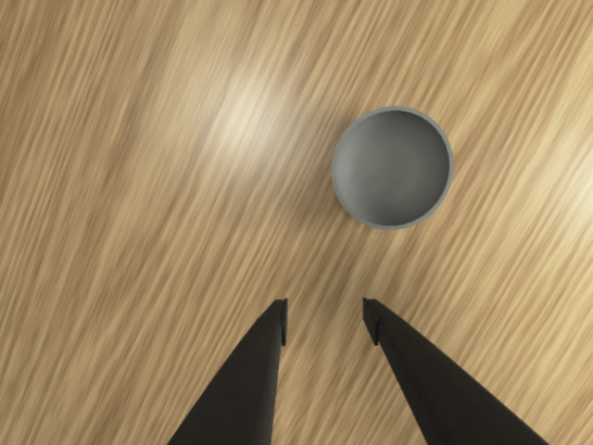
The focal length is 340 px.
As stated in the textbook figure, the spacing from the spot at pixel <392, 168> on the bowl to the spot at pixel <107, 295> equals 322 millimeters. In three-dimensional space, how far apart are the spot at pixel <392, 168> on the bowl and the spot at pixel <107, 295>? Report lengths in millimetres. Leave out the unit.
322

